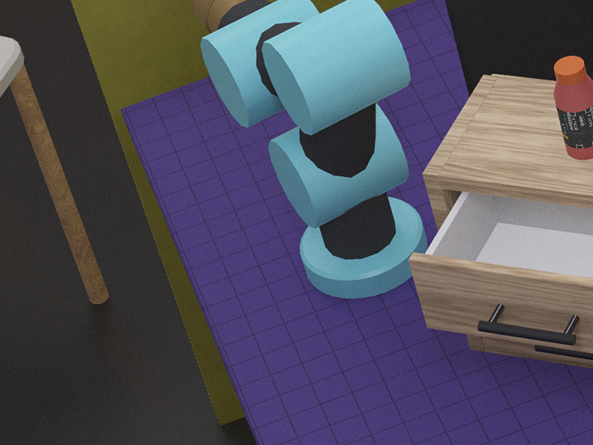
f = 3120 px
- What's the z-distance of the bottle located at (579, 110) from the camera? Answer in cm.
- 307 cm.
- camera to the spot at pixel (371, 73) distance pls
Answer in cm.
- 315 cm.
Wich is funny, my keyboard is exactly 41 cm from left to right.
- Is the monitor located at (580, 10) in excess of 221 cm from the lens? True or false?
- True.
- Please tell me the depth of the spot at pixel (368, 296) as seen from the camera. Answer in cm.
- 340 cm.
